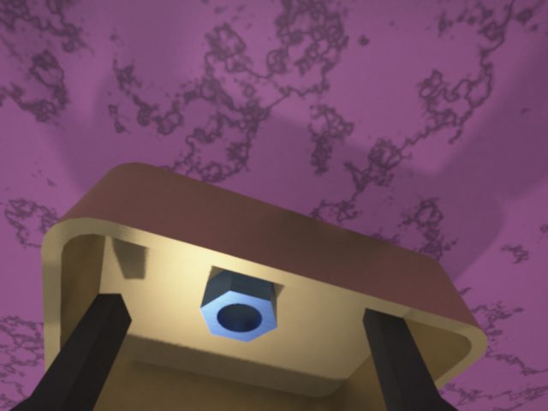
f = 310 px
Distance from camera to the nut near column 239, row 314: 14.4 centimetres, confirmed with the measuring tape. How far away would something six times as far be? Going by the figure you gave, it's 86.4 centimetres.
